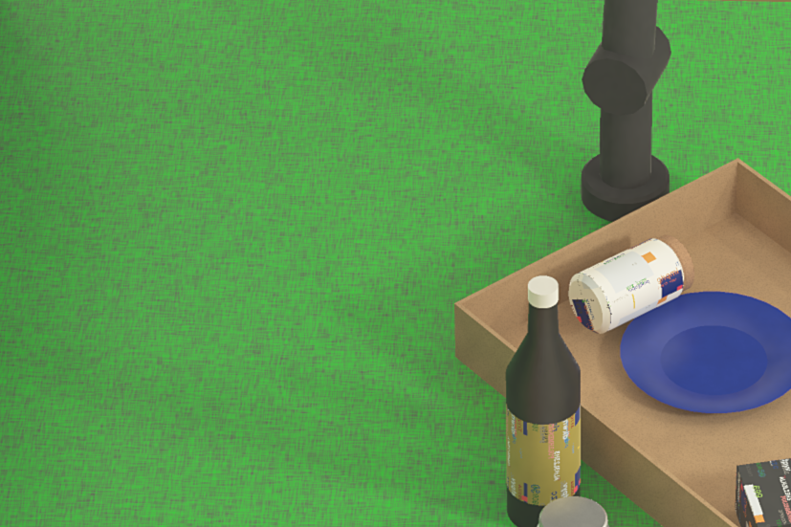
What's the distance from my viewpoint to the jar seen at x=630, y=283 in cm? 484 centimetres
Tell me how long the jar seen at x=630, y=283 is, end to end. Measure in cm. 14 centimetres
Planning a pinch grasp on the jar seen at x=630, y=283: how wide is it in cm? 7 centimetres
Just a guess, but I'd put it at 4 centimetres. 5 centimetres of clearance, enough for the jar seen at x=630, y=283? no
